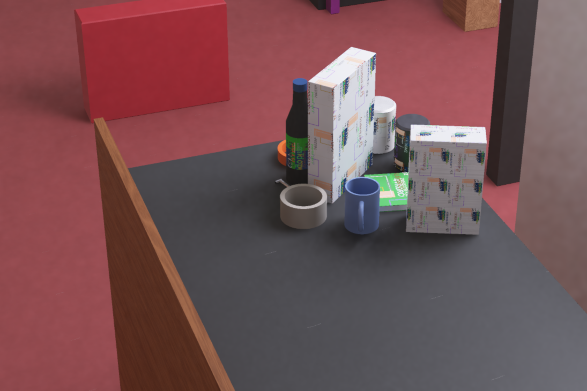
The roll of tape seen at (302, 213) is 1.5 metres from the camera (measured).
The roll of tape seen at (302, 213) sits 1.5 metres from the camera.
